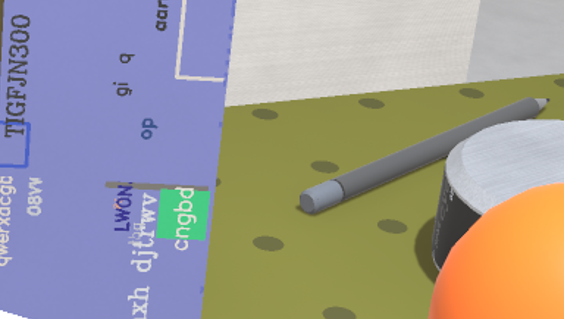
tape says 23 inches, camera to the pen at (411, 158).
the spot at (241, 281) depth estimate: 19.9 inches
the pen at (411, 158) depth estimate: 23 inches
